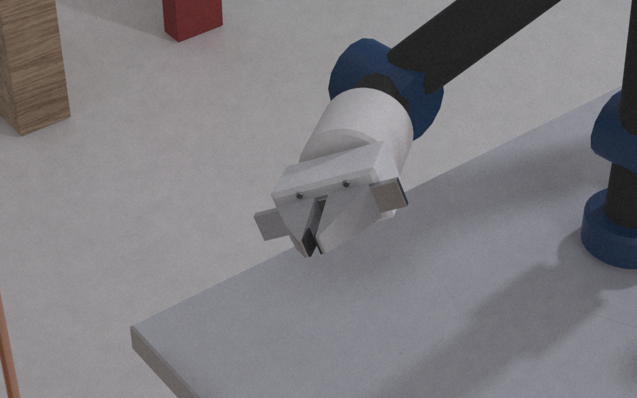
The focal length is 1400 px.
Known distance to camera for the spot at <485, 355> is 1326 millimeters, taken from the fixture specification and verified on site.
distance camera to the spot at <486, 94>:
3399 millimeters
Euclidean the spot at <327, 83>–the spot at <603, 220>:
2055 millimeters
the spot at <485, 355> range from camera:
1326 millimeters
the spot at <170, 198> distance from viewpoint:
3083 millimeters
